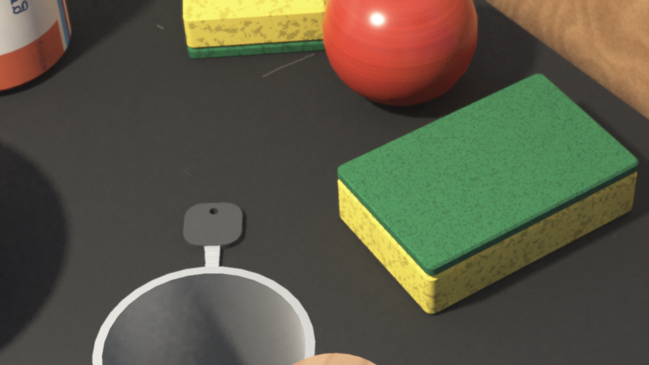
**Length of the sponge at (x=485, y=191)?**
approximately 0.116 m

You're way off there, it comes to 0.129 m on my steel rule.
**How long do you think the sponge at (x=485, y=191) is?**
0.129 m

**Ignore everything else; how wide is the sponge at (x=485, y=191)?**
approximately 0.086 m

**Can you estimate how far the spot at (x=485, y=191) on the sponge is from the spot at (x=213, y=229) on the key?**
approximately 0.136 m

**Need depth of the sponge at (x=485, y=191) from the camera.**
approximately 0.743 m

